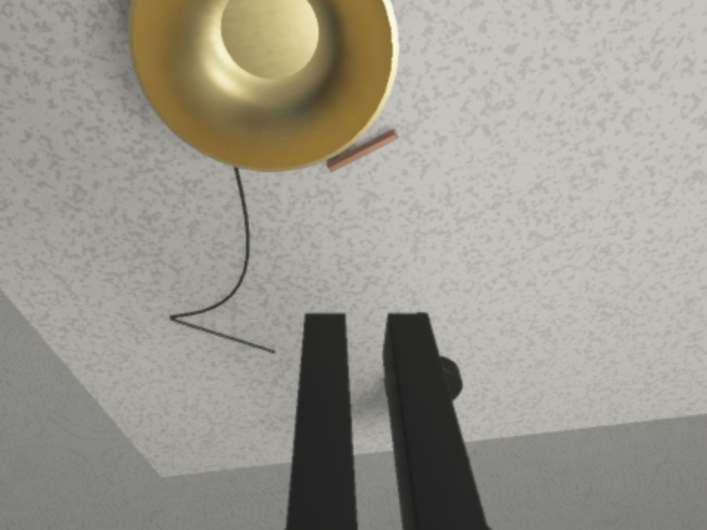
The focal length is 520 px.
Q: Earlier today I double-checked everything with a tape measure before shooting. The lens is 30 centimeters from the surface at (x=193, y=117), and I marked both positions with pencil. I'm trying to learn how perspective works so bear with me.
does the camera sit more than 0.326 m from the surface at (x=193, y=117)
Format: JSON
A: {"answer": false}
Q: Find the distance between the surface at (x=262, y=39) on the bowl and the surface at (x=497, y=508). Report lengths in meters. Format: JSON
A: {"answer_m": 2.449}
